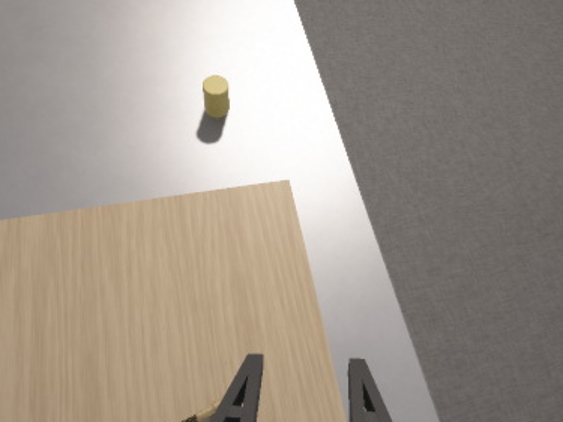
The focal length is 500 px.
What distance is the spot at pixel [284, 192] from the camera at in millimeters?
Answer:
432 mm
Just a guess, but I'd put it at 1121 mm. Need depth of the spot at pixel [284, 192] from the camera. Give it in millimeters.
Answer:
432 mm
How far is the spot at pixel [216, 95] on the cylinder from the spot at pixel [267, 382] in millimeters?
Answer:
236 mm
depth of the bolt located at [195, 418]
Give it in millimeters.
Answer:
346 mm
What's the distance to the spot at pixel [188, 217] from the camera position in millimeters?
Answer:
416 mm
